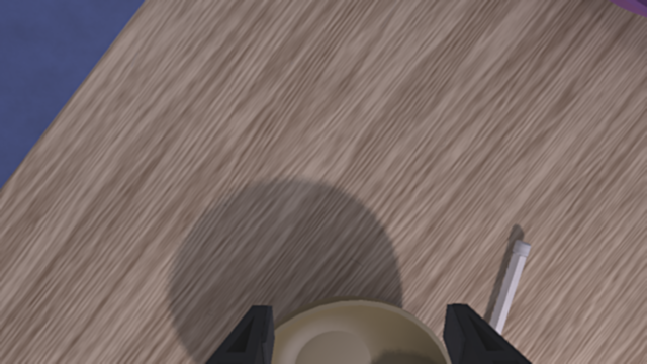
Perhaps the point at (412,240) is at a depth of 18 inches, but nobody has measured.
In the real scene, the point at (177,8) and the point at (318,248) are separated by 7 inches, point to point.
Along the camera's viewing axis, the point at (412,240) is 11 inches out.
